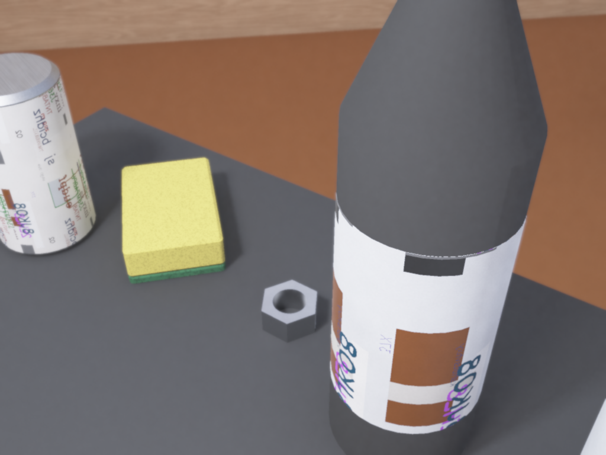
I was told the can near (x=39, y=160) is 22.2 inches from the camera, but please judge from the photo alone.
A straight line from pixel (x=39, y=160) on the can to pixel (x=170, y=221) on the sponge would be 3.5 inches long.
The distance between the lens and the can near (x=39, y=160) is 16.8 inches.
